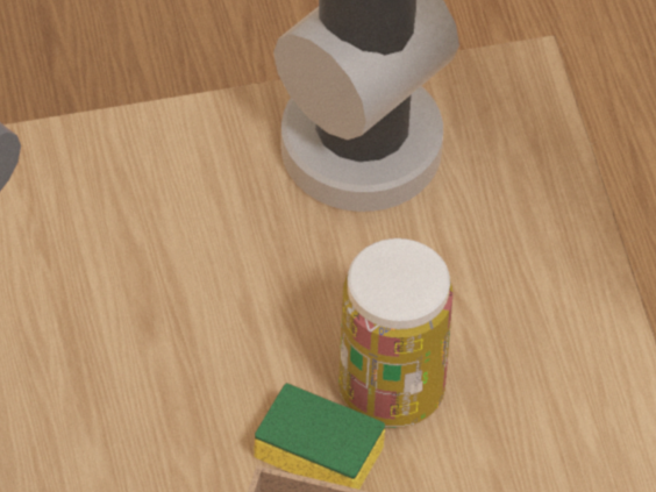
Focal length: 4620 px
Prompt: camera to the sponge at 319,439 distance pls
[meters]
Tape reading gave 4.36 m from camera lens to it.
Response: 4.36 m.

